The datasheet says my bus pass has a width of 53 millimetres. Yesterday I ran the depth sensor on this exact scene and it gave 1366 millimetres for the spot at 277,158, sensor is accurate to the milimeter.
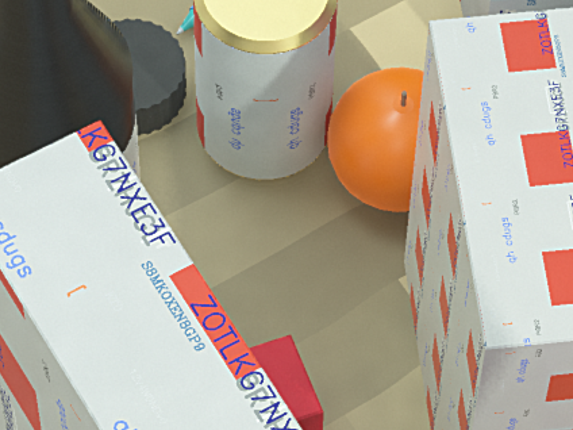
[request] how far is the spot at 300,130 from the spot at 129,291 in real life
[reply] 350 millimetres
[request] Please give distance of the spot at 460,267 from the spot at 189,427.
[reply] 207 millimetres
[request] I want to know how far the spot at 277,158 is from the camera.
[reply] 1366 millimetres
